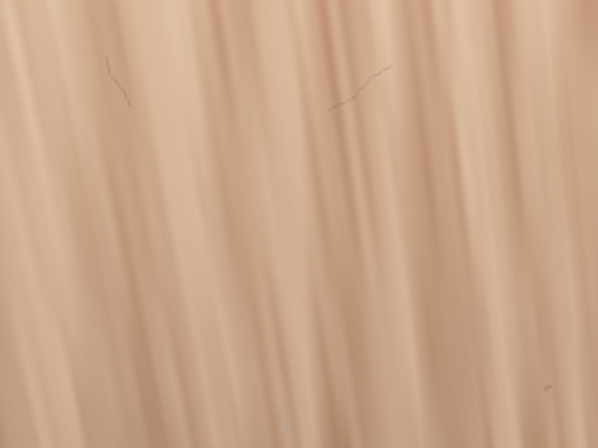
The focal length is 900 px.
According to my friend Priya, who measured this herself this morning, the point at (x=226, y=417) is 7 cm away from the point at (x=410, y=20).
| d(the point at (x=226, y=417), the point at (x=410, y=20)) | 7 cm |
